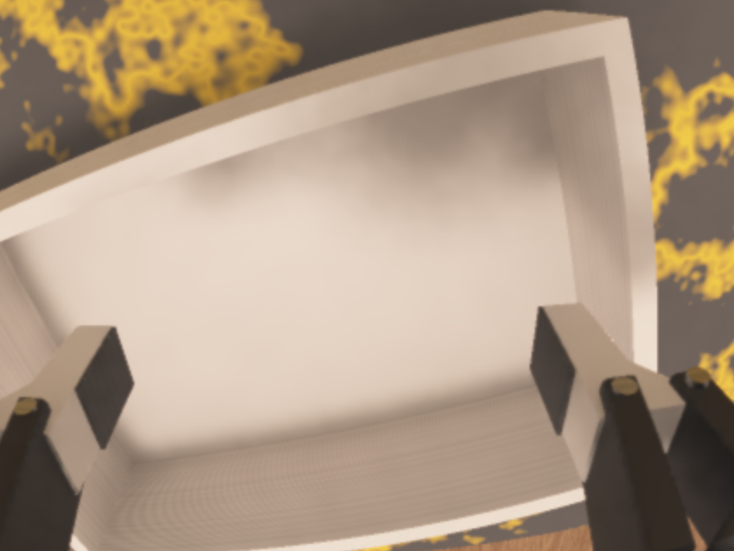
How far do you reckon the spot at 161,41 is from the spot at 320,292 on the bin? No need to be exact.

Somewhere around 10 cm.

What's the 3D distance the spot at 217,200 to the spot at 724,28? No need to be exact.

I'd say 19 cm.

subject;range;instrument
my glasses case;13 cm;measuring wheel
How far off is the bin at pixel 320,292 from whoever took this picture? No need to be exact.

It's about 20 cm away.

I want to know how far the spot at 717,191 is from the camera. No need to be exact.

The spot at 717,191 sits about 18 cm away.

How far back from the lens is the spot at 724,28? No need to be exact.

Estimated at 15 cm.

